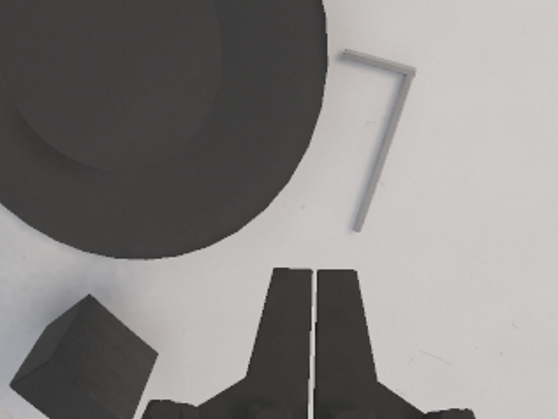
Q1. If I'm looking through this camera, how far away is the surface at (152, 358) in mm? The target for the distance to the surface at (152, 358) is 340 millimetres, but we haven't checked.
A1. About 273 mm

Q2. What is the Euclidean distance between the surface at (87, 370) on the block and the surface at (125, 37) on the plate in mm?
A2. About 167 mm

